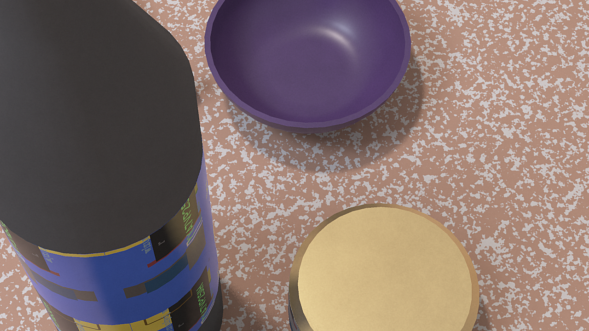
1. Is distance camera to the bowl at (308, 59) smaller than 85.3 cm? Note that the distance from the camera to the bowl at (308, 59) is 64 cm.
Yes.
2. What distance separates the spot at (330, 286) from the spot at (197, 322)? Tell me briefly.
It comes to 7.2 cm.
